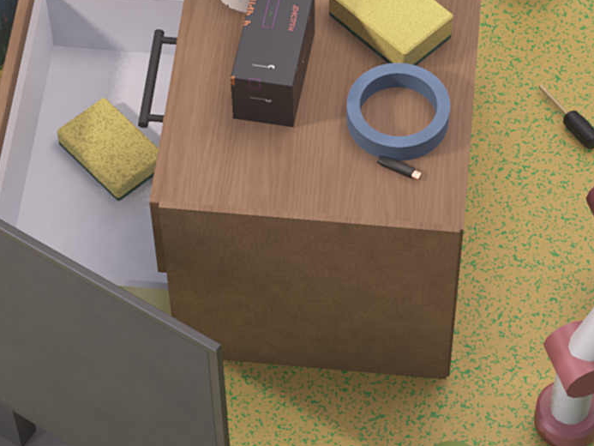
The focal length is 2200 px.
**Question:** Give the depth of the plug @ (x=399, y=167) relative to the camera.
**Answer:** 2.12 m

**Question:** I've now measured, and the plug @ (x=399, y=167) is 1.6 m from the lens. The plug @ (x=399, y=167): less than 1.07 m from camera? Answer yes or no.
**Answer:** no

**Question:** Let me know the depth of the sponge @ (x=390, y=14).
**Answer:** 1.65 m

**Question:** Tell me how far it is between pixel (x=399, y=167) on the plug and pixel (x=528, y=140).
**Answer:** 0.31 m

